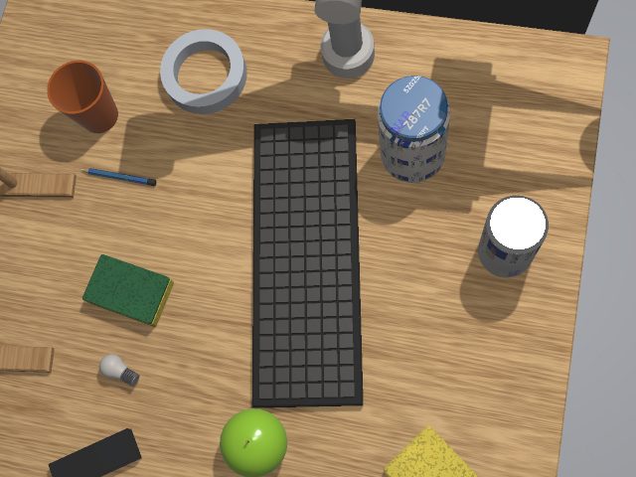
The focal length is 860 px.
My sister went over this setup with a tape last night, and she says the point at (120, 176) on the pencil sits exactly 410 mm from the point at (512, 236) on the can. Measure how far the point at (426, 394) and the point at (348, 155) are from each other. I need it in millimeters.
It comes to 250 mm.
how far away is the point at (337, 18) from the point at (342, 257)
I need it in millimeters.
228 mm
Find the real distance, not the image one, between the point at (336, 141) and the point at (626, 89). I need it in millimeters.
880 mm
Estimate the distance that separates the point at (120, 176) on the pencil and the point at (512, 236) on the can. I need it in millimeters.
410 mm
